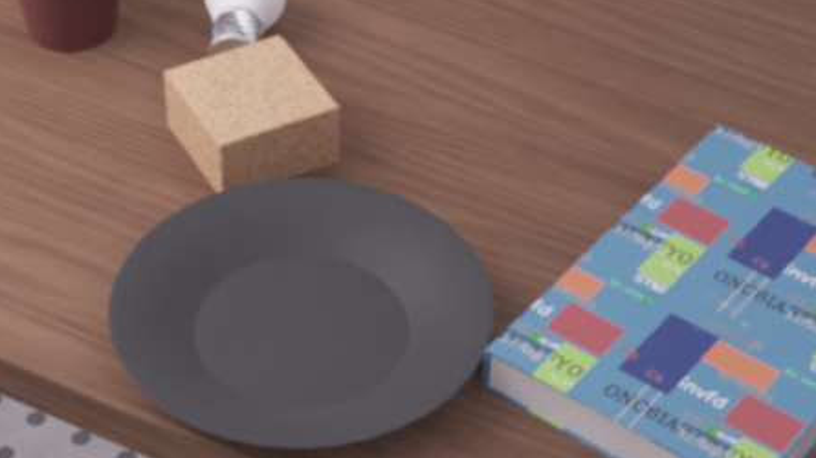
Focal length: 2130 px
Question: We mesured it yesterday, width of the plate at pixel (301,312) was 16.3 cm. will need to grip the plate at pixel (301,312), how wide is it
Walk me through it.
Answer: True size = 16.3 cm (given)
Answer: 16.3 cm
